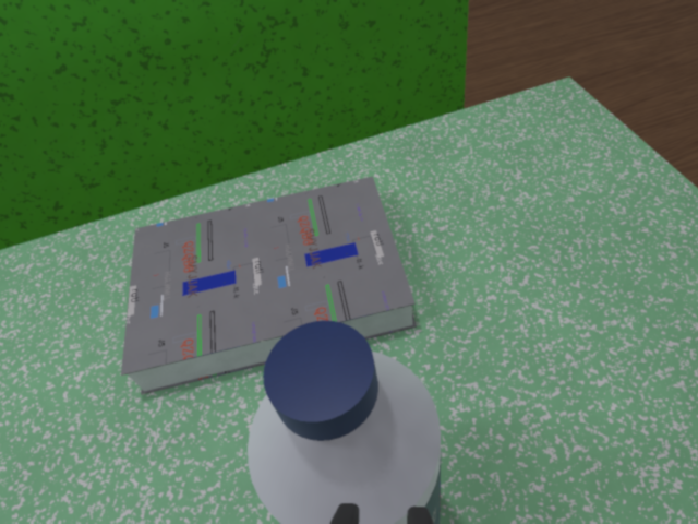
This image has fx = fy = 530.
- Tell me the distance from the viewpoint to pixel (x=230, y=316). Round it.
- ~32 cm
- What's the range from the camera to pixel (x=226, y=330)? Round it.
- ~31 cm
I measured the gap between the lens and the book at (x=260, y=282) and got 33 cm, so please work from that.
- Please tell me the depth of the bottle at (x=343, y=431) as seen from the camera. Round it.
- ~14 cm
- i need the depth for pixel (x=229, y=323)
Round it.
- ~31 cm
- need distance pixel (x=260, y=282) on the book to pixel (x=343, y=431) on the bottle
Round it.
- ~20 cm
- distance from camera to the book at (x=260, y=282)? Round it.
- 33 cm
